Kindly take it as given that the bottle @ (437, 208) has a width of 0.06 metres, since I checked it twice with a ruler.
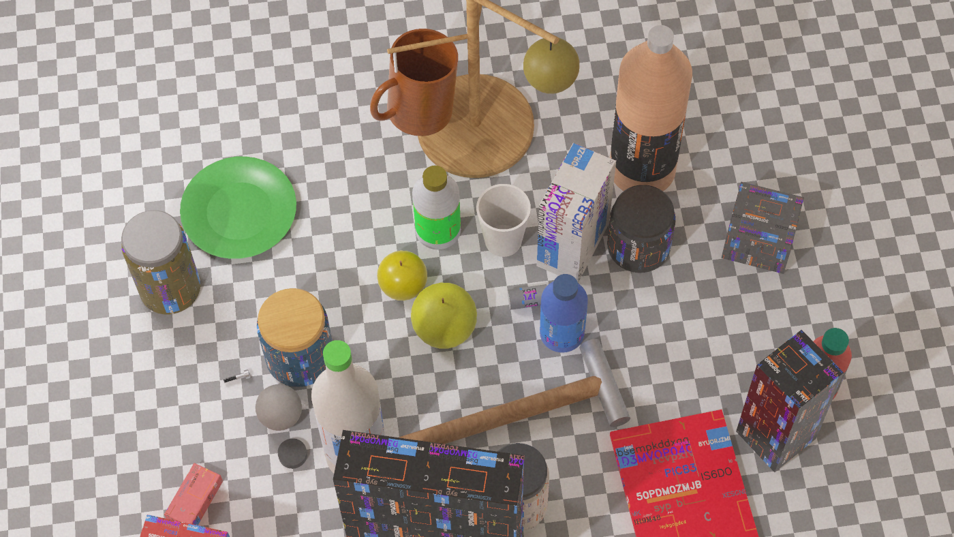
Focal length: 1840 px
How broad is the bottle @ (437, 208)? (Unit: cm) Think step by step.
Physical size = 6.0 cm (your figure)
There's nothing to calculate: the width is 6.0 cm.
